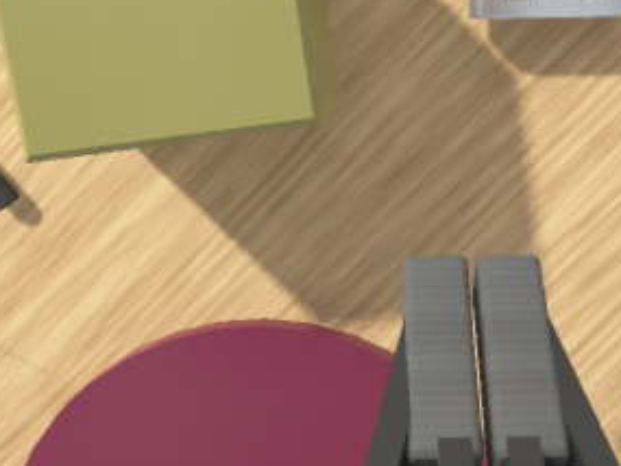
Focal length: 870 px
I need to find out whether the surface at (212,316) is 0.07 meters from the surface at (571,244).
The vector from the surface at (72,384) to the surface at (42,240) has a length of 0.027 meters.
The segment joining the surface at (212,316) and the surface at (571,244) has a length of 0.064 meters.
